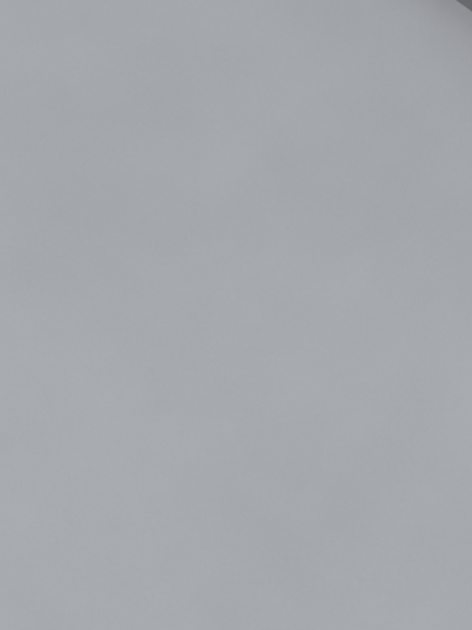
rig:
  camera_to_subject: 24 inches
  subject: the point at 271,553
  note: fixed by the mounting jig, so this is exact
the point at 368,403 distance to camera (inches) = 24.5
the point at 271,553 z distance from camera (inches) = 24
